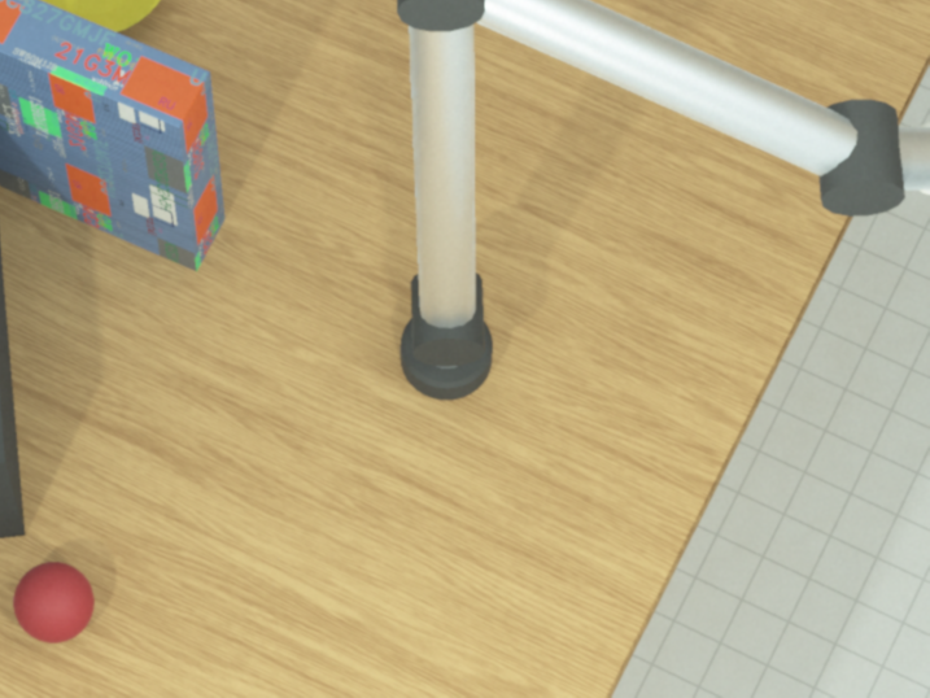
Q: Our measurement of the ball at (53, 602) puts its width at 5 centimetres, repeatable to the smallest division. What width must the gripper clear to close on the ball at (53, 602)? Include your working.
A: Real size ≈ 5.0 cm (your figure)
Answer: 5.0 cm
